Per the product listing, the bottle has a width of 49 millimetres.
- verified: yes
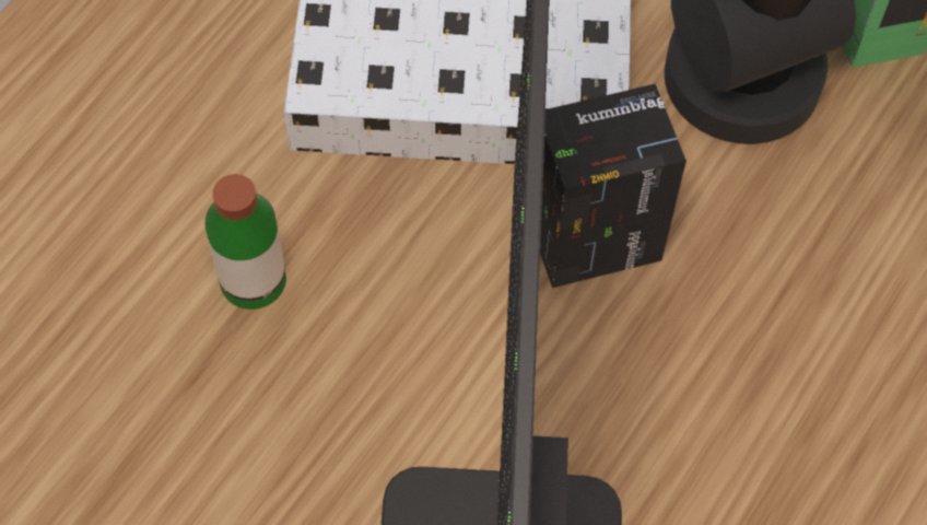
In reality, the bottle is 49 millimetres wide.
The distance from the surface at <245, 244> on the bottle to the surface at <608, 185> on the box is 260 millimetres.
